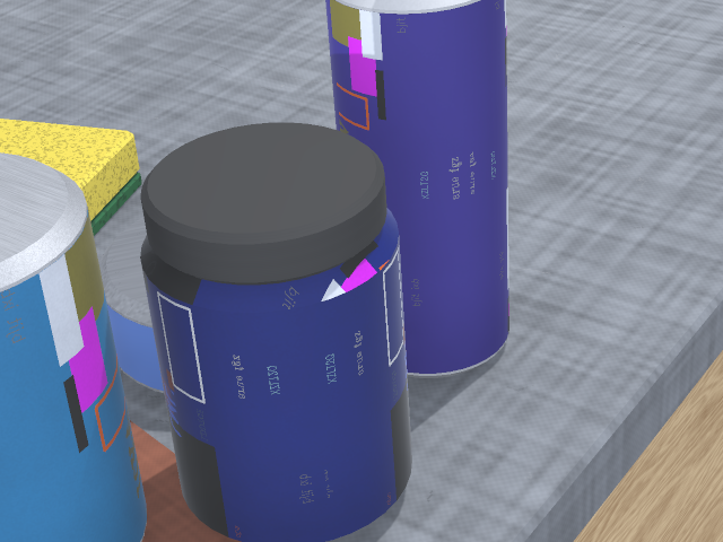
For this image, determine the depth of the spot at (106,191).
21.8 in
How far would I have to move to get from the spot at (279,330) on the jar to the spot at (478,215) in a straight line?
4 in
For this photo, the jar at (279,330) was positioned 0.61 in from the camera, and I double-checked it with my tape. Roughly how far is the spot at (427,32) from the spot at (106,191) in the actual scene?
8.2 in
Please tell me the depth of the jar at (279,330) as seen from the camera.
I think there's been a mix-up: it looks like 13.6 in, not 0.61 in.
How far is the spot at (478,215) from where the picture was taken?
16.8 in
